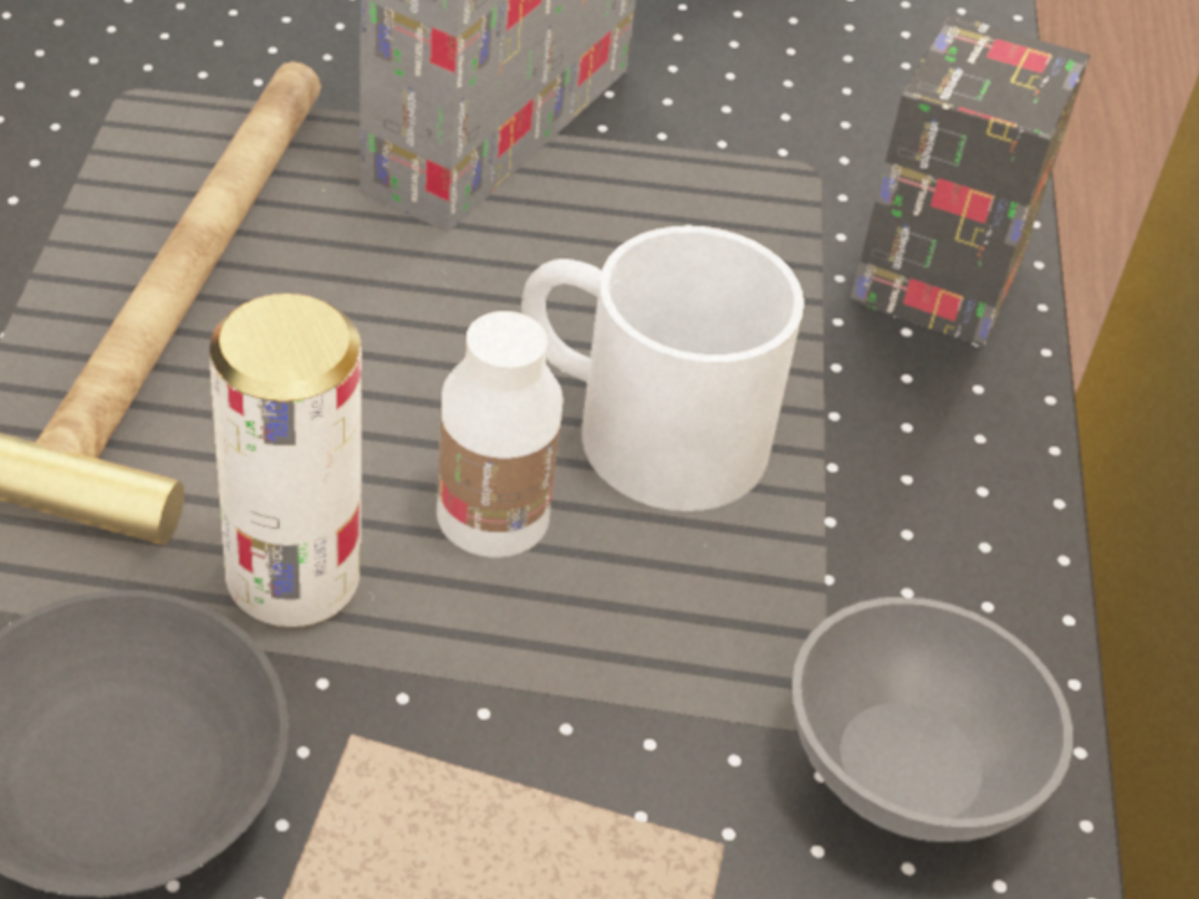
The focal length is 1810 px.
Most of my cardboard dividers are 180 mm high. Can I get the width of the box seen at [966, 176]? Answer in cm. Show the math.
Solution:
Depth: about 77.5 cm
Edges: (888, 151), (1041, 202)
Apparent size = sqrt((1041 - 888)^2 + (202 - 151)^2) = 161 px
True size = depth * apparent size / focal length = 77.5 * 161 / 1810 = 6.9 cm
